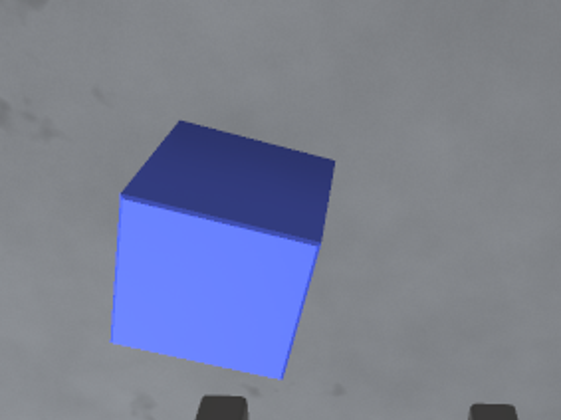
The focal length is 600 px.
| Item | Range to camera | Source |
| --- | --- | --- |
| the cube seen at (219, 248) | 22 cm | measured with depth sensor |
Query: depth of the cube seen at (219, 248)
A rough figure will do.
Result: 22 cm
